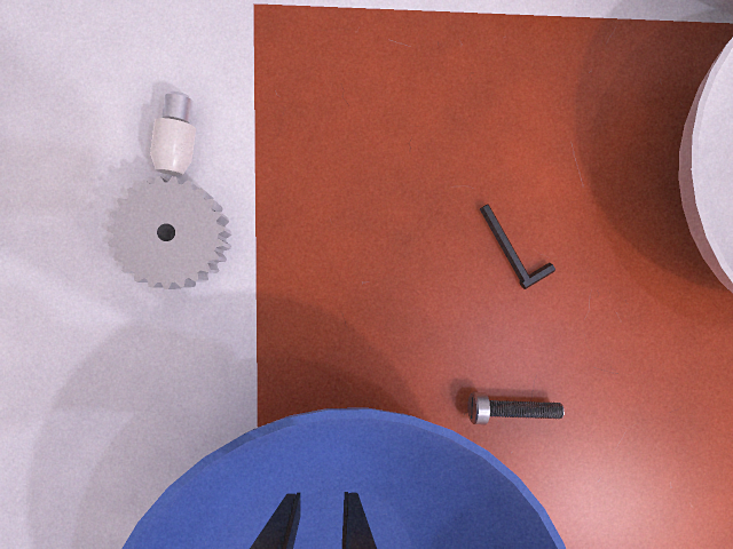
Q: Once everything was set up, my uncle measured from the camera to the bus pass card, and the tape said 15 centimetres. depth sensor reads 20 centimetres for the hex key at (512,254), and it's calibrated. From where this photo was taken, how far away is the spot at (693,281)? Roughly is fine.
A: 21 centimetres
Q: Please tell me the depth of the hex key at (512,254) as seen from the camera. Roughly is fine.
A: 20 centimetres
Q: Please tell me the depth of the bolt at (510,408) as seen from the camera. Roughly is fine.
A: 19 centimetres
